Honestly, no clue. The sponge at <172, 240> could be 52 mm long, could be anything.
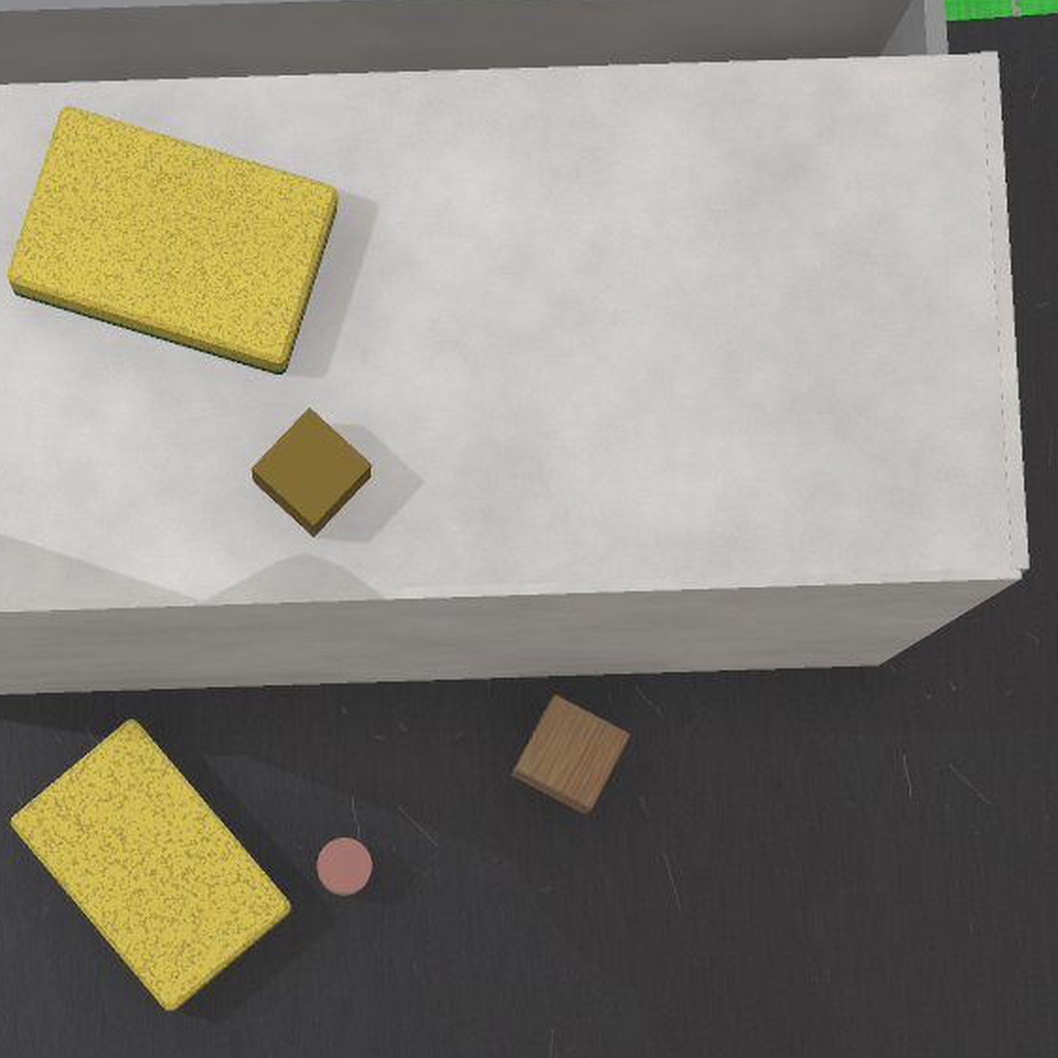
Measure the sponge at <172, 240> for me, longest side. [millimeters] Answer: 106 mm
